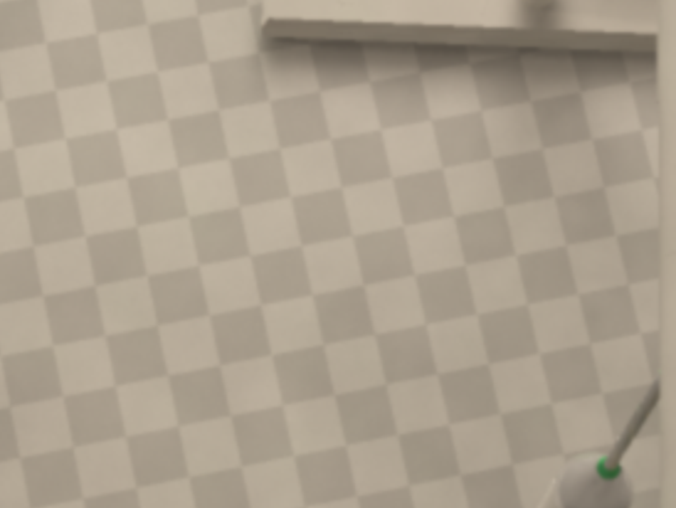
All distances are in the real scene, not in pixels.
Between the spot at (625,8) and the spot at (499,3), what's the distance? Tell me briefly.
About 3.7 cm apart.
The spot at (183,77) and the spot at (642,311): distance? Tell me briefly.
About 15.1 cm, straight-line.
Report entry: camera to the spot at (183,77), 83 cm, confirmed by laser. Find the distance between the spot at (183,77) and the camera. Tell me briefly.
I'll go with the given 83 cm.
